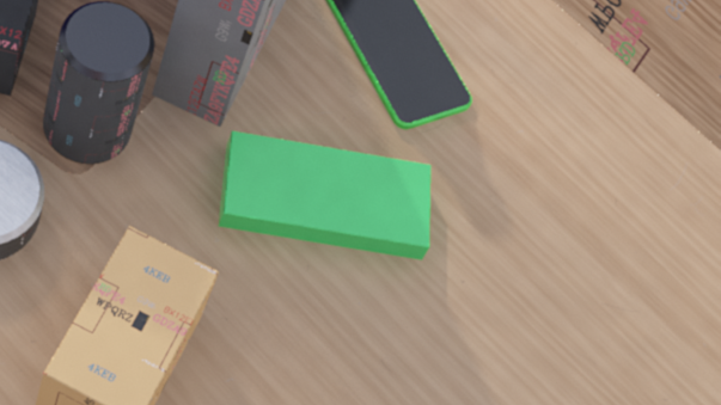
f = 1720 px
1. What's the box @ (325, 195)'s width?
0.07 metres
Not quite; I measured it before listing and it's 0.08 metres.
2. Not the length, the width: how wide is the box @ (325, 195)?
0.08 metres
